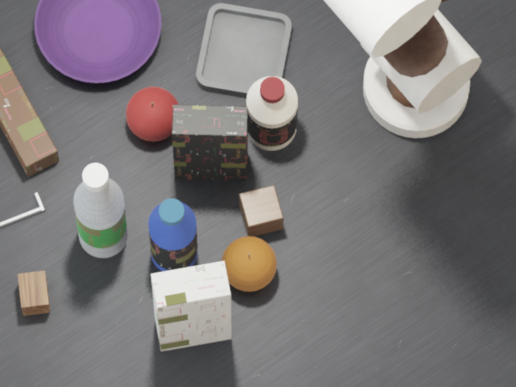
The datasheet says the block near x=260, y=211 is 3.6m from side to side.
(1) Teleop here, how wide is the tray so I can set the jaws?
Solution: 0.11m
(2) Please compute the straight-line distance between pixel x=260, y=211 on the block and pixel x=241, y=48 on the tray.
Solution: 0.23m
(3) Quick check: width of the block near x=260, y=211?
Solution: It looks closer to 0.05m, so I'd double-check that 3.6m.
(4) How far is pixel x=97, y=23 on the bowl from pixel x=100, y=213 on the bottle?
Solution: 0.34m
